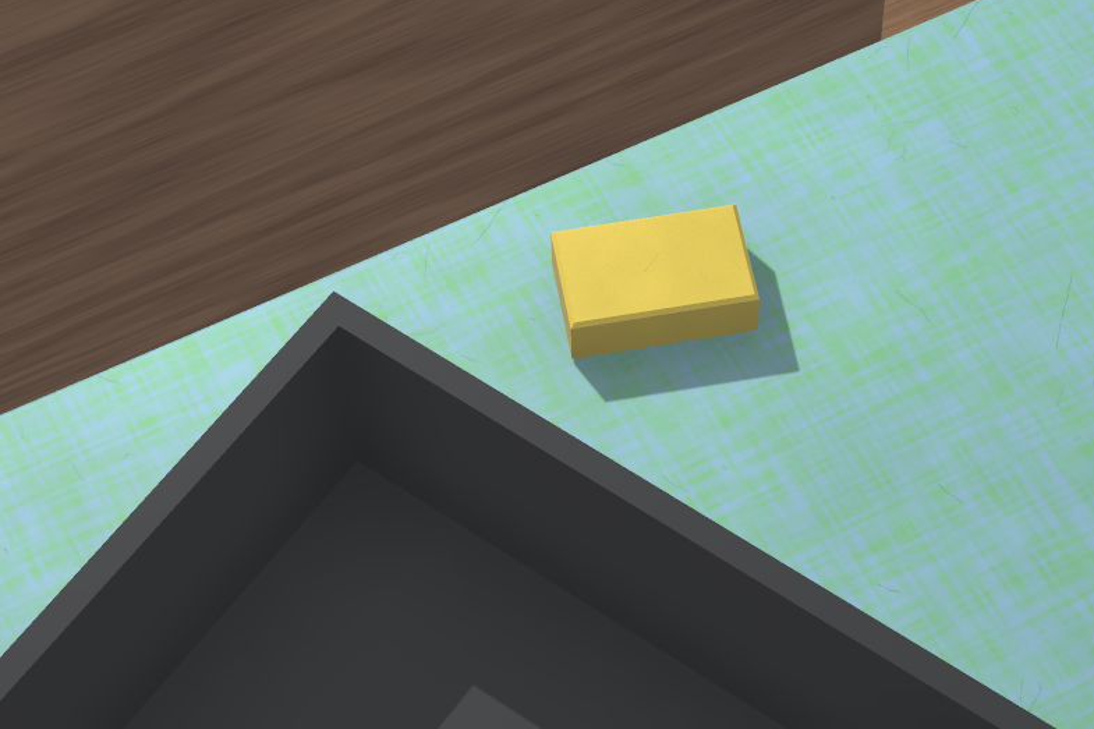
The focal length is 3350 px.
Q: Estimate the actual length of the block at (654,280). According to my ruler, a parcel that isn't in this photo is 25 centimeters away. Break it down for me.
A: Depth ~ 99.8 cm
Edge pixels: (560, 296), (750, 266)
Apparent size = sqrt((750 - 560)**2 + (296 - 266)**2) = 192 px
True size = depth * apparent size / focal length = 99.8 * 192 / 3350 = 5.7 cm
